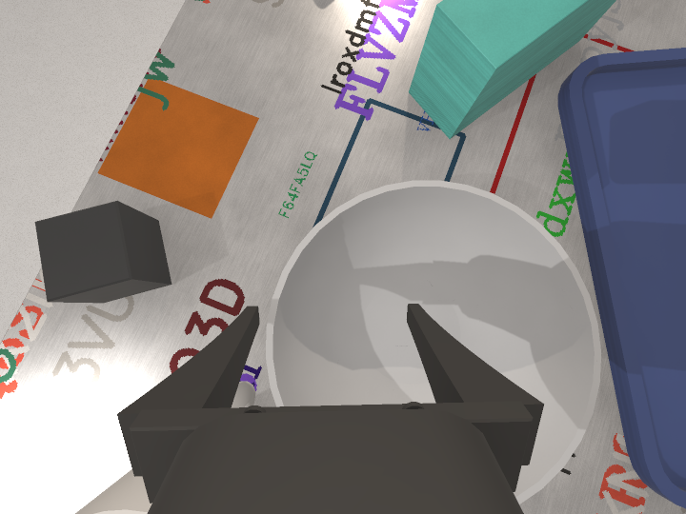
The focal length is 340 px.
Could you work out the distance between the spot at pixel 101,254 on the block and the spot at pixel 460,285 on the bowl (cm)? 18.6 cm
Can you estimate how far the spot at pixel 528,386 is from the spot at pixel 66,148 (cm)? 145.2 cm
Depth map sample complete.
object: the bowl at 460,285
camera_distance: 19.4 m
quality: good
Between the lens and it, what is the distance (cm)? About 19.4 cm, going by the photo. Is 19.4 m a typo?
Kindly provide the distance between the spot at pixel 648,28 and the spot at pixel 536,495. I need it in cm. 30.3 cm
